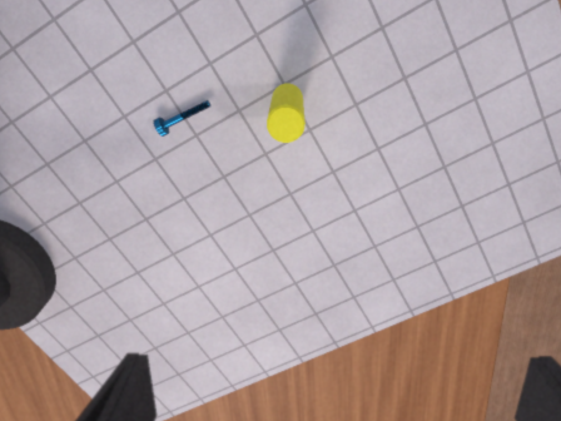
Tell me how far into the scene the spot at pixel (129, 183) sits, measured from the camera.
31.9 cm

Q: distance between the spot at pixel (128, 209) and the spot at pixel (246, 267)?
9.6 cm

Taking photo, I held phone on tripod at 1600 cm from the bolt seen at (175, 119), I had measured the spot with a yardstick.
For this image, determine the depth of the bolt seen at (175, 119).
That 1600 cm doesn't fit this picture. I'd estimate 28.9 cm.

